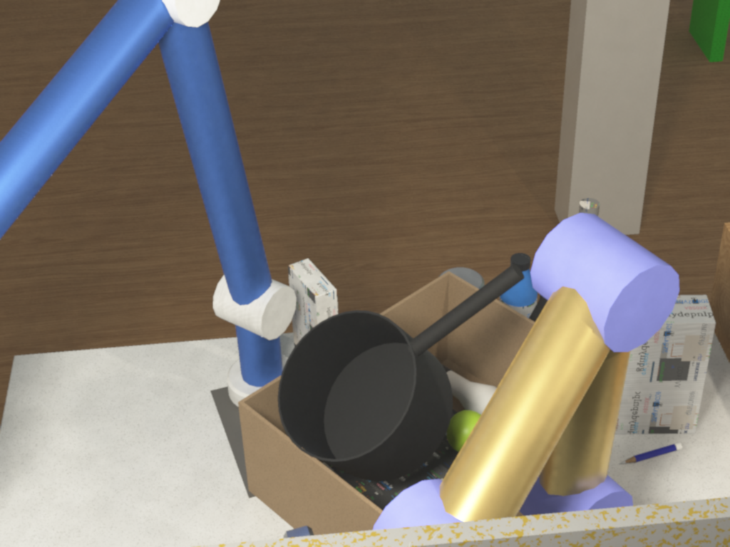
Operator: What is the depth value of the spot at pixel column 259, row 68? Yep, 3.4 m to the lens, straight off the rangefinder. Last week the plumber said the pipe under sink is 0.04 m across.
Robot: 3.4 m
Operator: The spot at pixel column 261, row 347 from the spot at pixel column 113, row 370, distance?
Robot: Roughly 0.22 m
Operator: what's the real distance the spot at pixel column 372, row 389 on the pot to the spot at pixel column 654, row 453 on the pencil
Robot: Roughly 0.33 m
